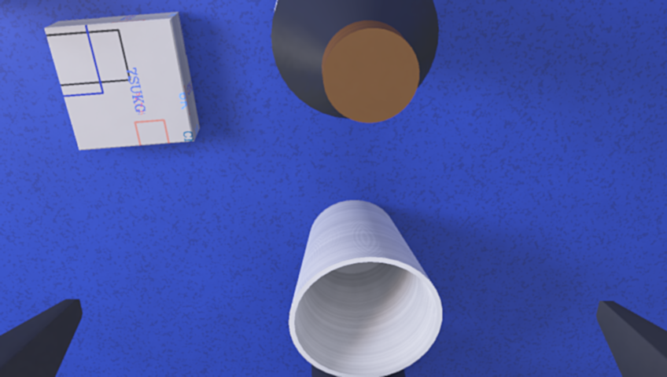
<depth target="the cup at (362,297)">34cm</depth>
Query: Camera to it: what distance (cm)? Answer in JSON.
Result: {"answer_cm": 34}
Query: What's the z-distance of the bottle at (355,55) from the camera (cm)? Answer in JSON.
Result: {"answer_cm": 14.4}
